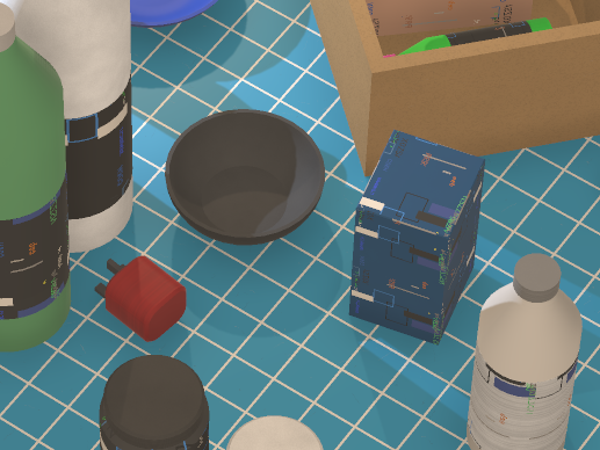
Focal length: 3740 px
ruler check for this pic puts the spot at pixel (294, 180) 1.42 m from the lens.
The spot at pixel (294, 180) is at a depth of 1.42 m.
